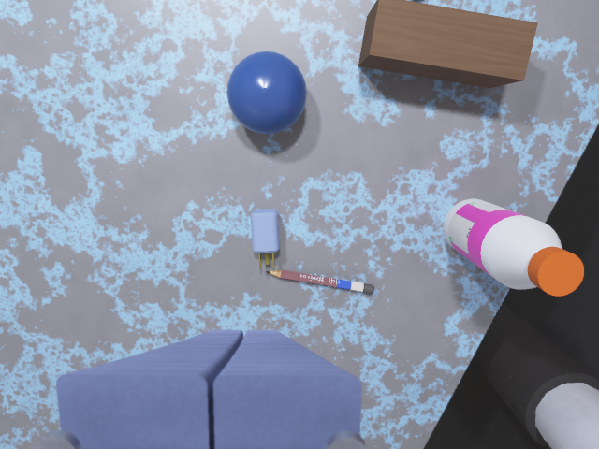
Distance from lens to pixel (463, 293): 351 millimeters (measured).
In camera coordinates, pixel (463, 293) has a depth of 351 millimeters.
